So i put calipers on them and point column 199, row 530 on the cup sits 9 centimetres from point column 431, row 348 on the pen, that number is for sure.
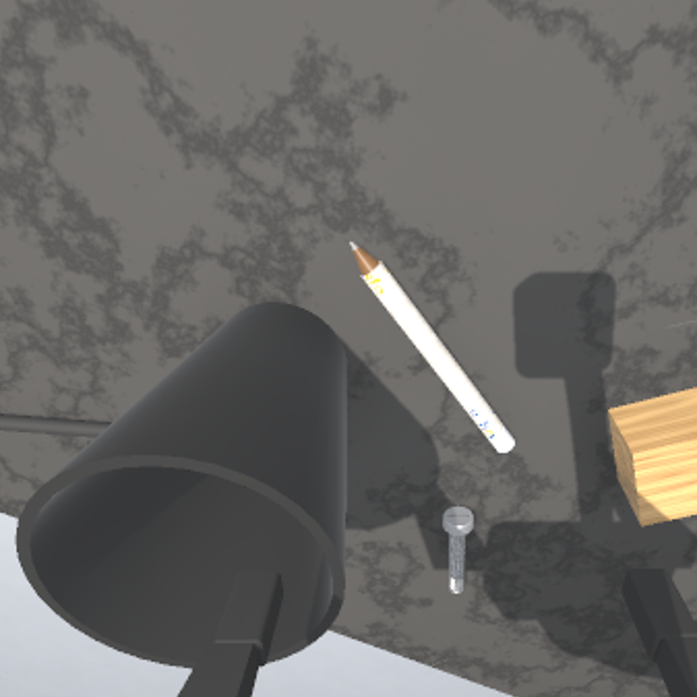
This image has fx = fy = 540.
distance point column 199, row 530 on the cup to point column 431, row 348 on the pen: 9 centimetres
